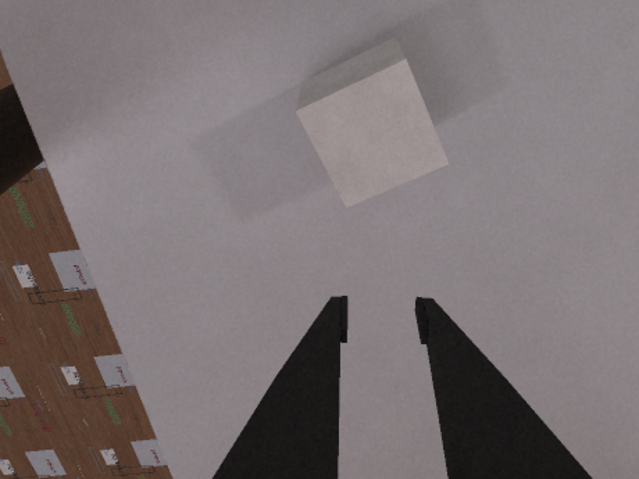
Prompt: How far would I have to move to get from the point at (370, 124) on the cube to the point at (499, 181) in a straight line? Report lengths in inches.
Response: 4.7 in

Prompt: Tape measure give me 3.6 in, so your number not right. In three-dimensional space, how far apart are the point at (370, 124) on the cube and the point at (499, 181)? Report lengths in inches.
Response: 3.6 in

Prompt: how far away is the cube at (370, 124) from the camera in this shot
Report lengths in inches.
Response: 8.4 in

